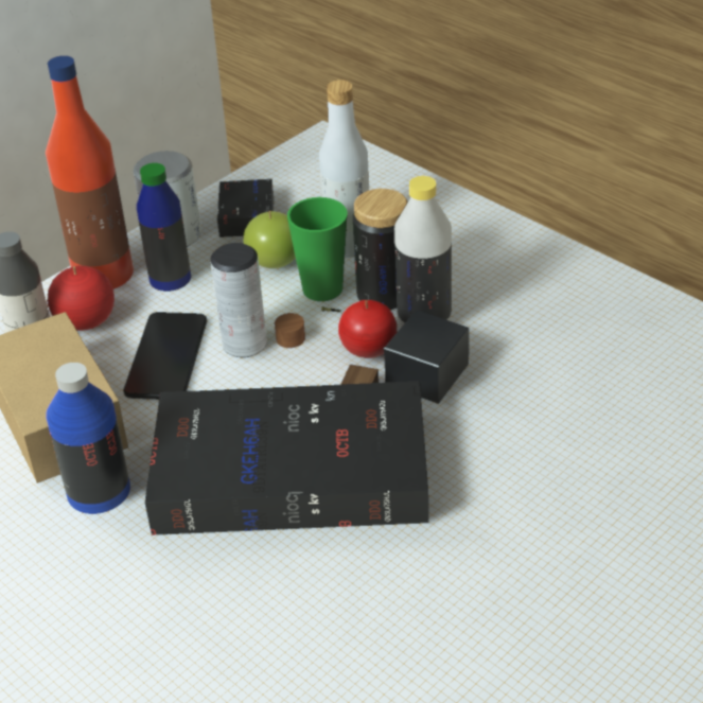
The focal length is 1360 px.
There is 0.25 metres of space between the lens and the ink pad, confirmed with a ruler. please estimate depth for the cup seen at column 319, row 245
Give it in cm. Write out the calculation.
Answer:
Actual size ≈ 6.0 cm
Opposite edges: (294, 249), (345, 249)
Size in pixels = 345 - 294 = 51 px
Distance = focal length · actual size / size in pixels = 1360 · 6.0 / 51 = 160.0 cm
